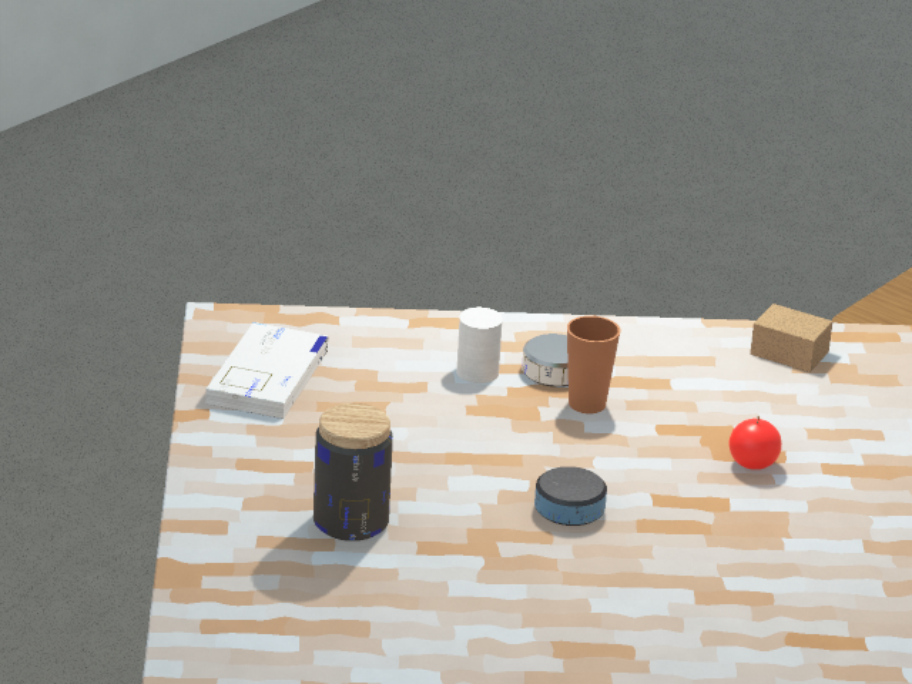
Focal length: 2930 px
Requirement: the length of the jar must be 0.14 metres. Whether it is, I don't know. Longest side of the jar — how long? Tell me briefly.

around 0.16 metres

